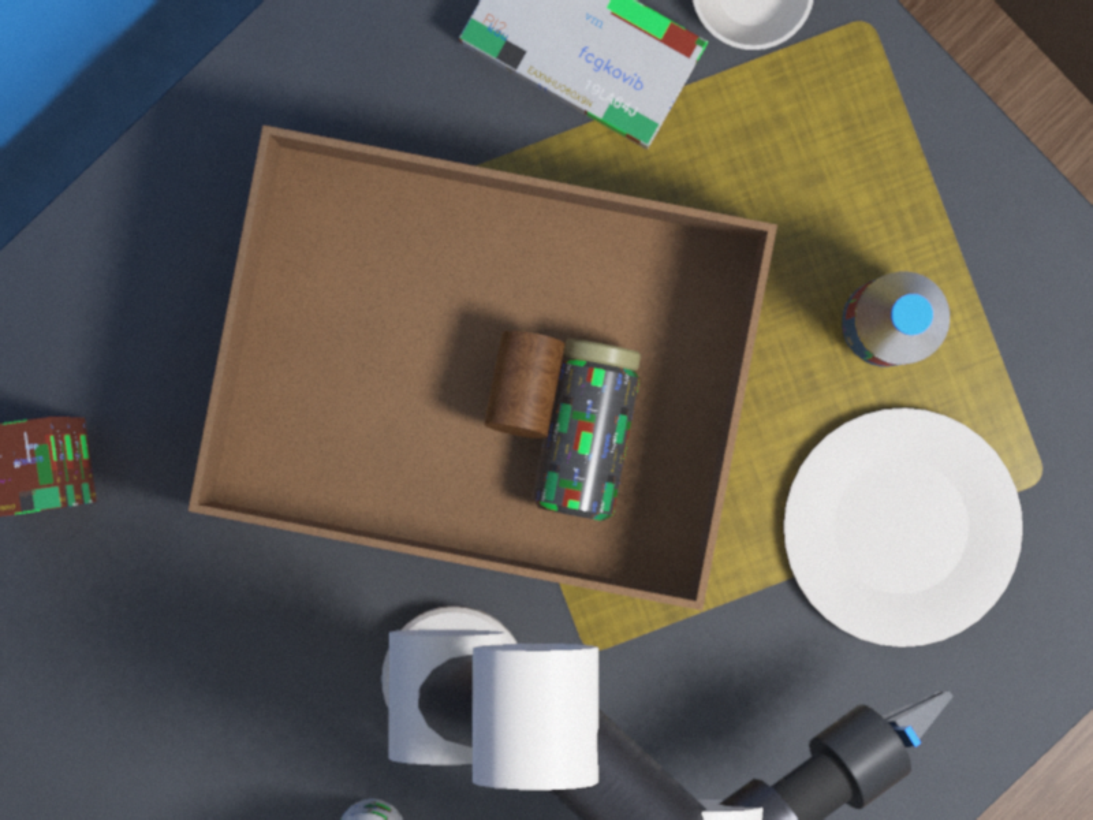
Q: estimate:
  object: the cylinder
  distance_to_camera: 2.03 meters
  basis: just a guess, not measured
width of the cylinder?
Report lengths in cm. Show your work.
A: Distance from the camera ≈ 260.2 cm
Edge pixels: (494, 378), (554, 390)
Size in pixels = √((554 - 494)² + (390 - 378)²) = 61 px
Focal length ≈ 3340 px
Actual size = distance from the camera · size in pixels / focal length = 260.2 · 61 / 3340 = 4.8 cm
